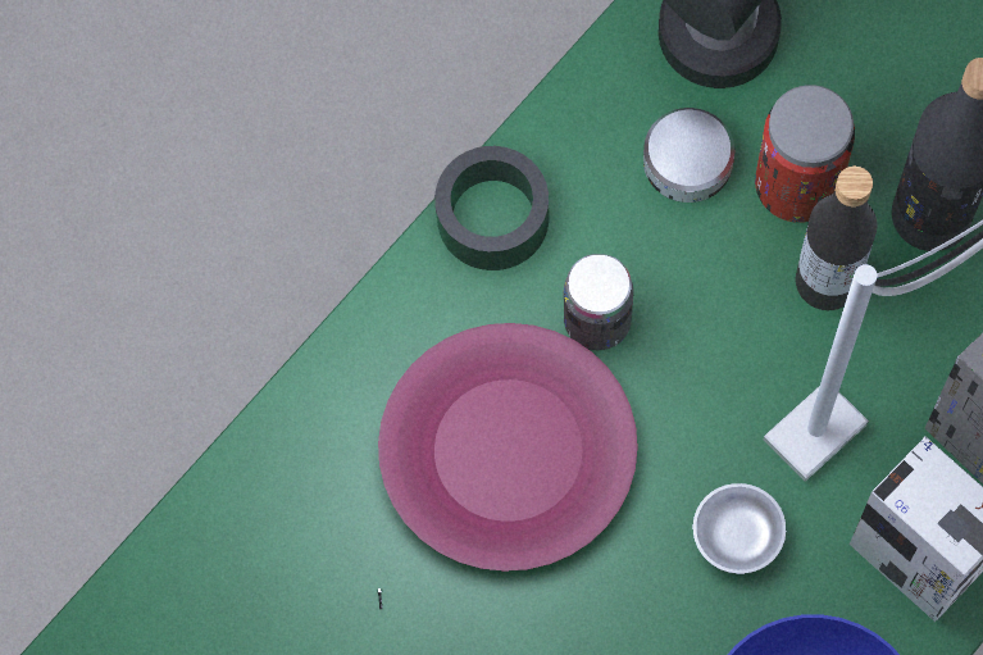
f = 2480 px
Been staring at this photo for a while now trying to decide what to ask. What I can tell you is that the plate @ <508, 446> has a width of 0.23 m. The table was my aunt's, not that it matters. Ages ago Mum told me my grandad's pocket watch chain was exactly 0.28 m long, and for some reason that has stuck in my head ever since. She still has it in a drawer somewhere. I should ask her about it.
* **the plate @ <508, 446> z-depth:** 2.23 m.
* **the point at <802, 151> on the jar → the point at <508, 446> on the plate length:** 0.37 m.
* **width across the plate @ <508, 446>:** 0.23 m.
